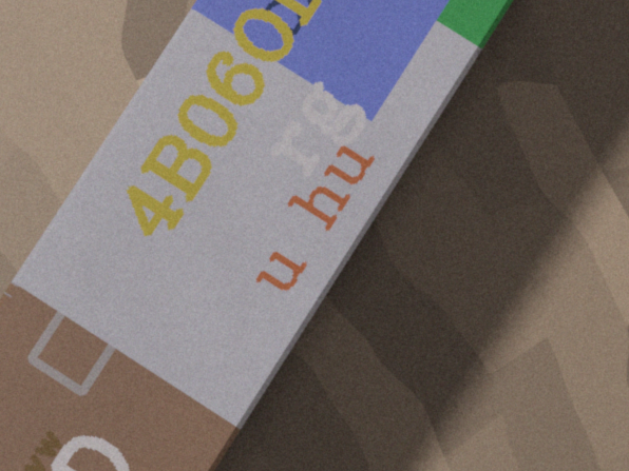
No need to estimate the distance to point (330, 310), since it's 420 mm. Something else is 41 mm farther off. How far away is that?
Going by the figure you gave, it's 461 mm.
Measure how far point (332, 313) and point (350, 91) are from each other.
I get 65 mm.
